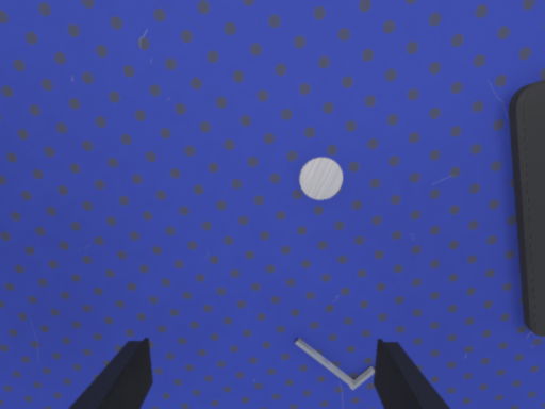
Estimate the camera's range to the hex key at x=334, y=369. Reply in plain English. Looks like 0.195 m.
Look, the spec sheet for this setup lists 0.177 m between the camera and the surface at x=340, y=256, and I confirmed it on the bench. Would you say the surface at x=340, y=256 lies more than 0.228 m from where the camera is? no
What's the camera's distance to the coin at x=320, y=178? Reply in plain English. 0.162 m.
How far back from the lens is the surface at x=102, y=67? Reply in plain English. The camera is 0.15 m from the surface at x=102, y=67.
